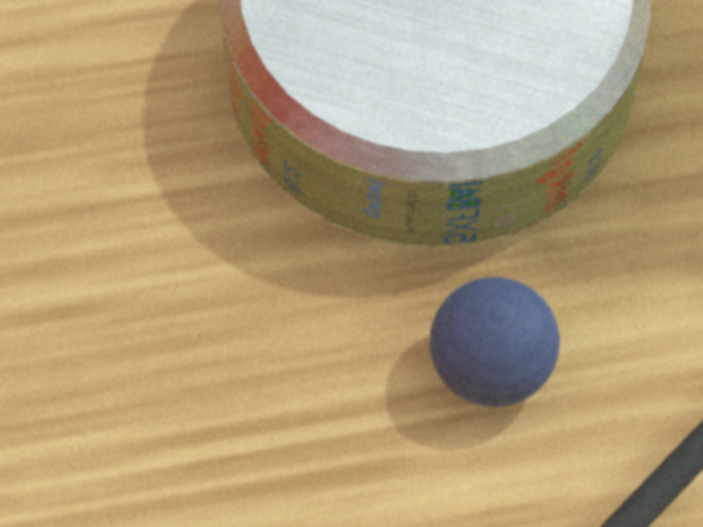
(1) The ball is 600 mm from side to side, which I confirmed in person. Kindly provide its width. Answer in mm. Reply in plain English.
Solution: I think there's been a mix-up: it looks like 24 mm, not 600 mm.
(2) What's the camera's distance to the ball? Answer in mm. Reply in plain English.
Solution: Looks like 398 mm.
